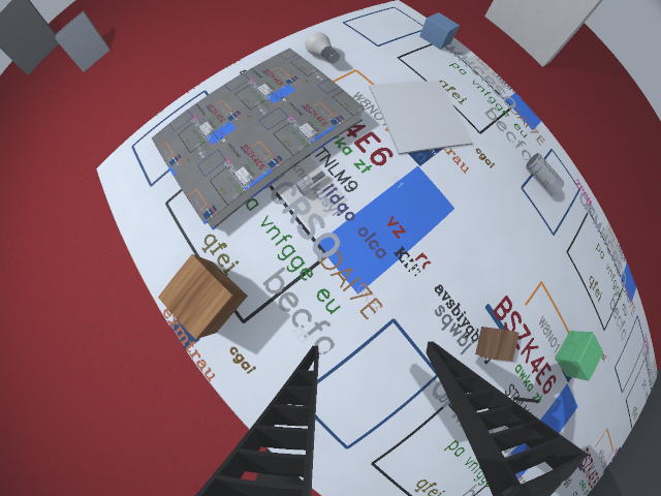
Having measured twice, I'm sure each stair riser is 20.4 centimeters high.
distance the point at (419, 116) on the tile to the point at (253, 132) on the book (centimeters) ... 18
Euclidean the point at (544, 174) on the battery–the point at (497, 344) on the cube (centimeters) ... 20.9
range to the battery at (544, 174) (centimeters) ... 25.3
